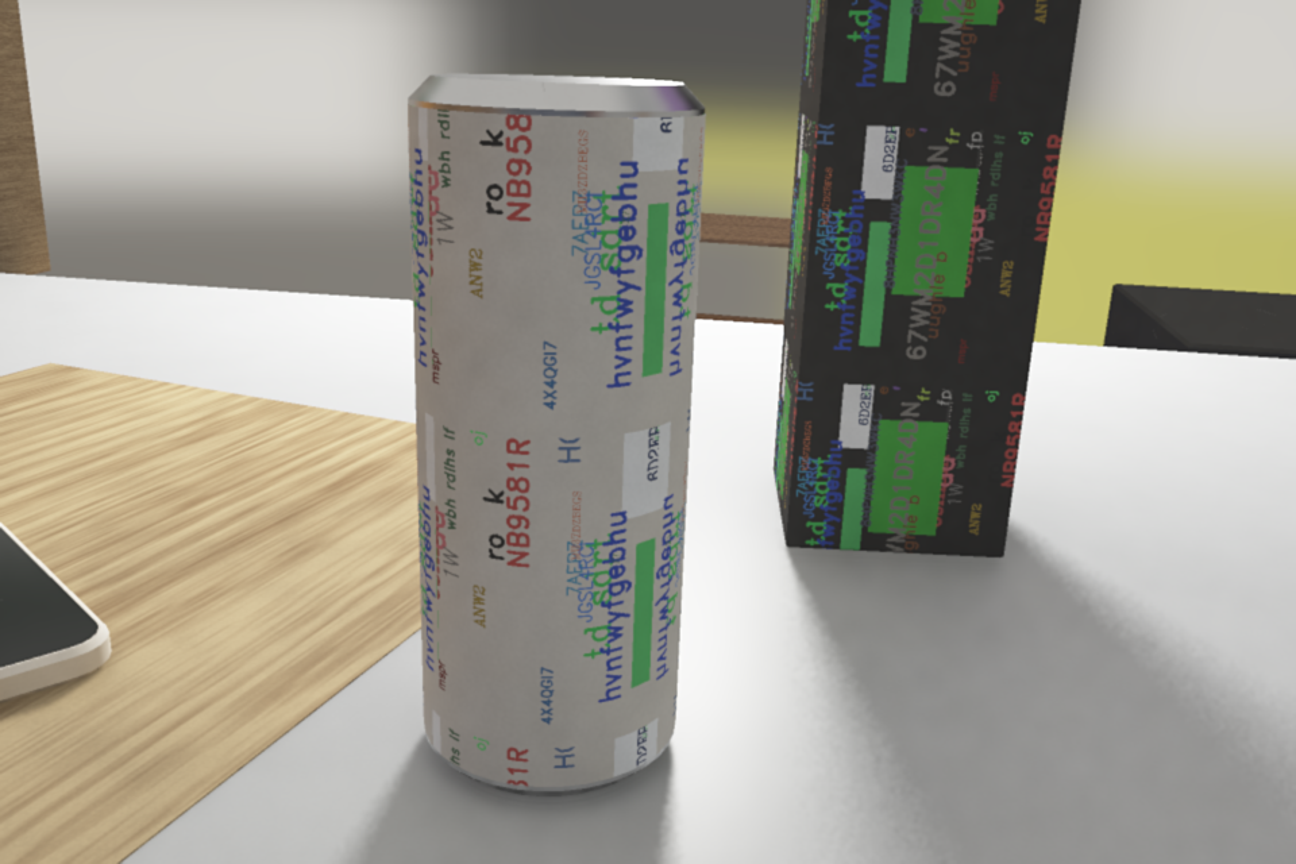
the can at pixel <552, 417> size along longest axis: 13.2 centimeters
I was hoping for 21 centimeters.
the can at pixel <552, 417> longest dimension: 13.2 centimeters
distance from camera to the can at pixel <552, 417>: 20.3 centimeters
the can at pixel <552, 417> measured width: 5 centimeters
